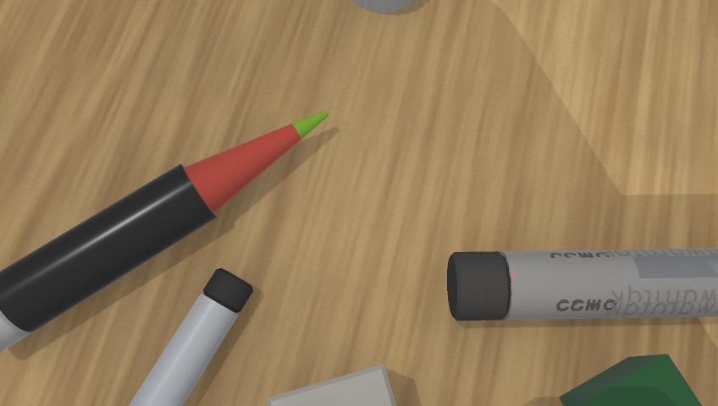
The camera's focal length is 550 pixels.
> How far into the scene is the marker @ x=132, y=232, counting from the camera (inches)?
That's 5.9 in.
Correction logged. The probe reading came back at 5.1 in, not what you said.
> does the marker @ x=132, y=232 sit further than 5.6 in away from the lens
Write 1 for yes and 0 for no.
0
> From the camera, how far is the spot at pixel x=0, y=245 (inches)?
That's 5.7 in.
